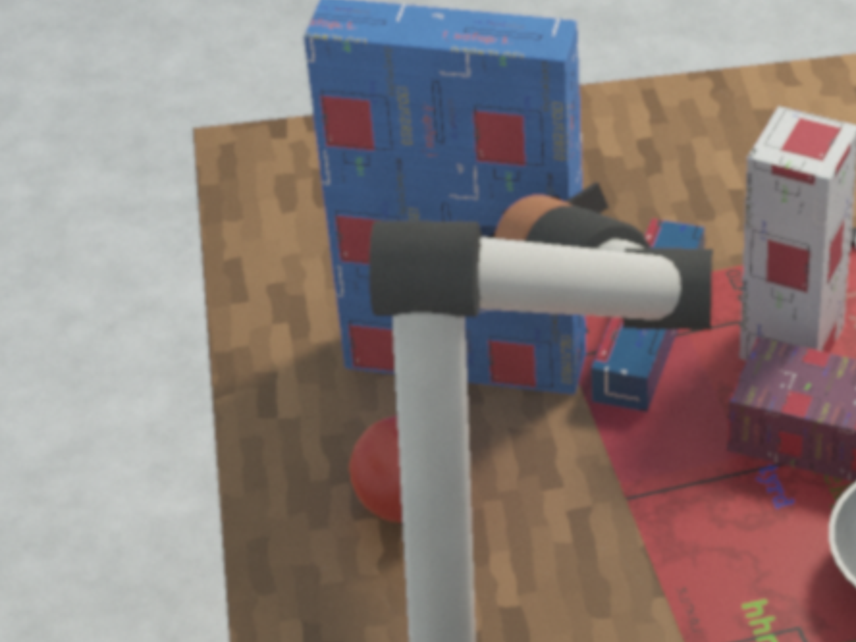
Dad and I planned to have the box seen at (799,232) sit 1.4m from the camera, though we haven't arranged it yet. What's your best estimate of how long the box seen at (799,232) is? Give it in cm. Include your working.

Distance from the camera ≈ 188.8 cm
Edges: (787, 341), (805, 114)
Span in the image = √((805 - 787)² + (341 - 114)²) = 228 px
Focal length ≈ 2390 px
True span = distance from the camera · span in the image / focal length = 188.8 · 228 / 2390 = 18.0 cm
